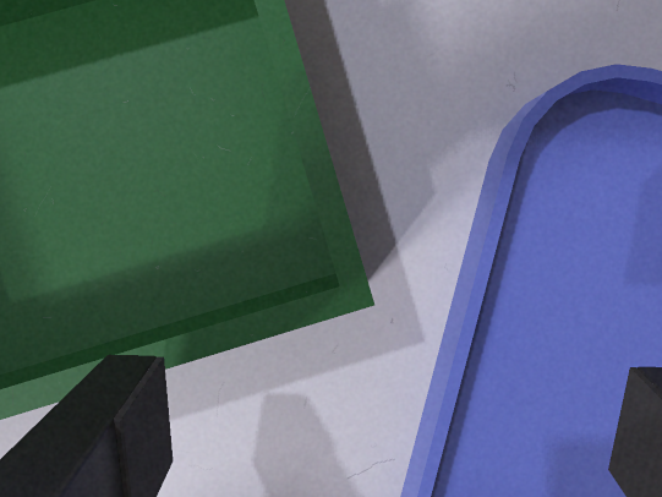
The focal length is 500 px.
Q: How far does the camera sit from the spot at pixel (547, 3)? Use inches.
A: 5.2 inches.
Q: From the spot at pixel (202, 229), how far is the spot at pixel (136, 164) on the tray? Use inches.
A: 0.9 inches.
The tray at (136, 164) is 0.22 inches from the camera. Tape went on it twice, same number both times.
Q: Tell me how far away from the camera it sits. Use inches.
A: Roughly 5.1 inches. The 0.22 inches figure must have the wrong number or unit.
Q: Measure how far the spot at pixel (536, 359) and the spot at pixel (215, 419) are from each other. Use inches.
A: 3.4 inches.
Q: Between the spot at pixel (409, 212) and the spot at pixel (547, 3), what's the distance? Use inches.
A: 2.7 inches.
